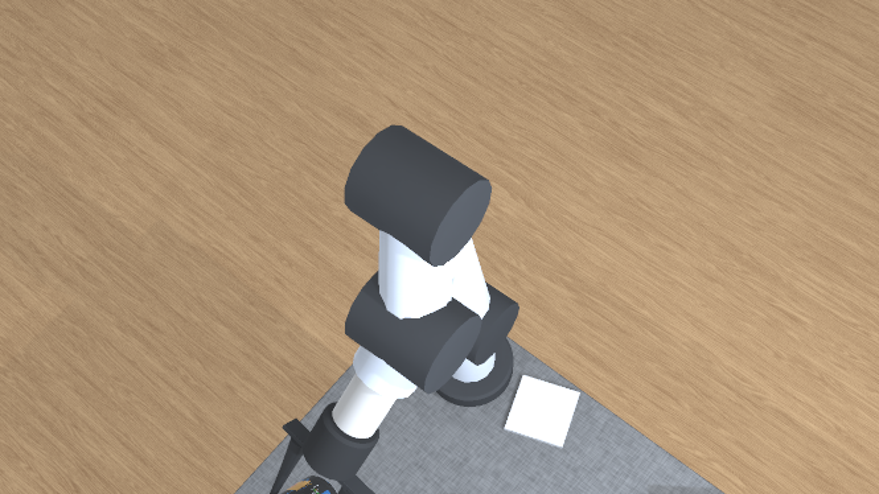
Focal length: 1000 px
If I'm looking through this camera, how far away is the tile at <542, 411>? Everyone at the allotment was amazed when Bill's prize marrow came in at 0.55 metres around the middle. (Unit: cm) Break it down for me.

Real size ≈ 8.6 cm
Edges: (514, 401), (571, 420)
Size in pixels = √((571 - 514)² + (420 - 401)²) = 60 px
Distance = focal length × real size / size in pixels = 1000 × 8.6 / 60 = 143.3 cm
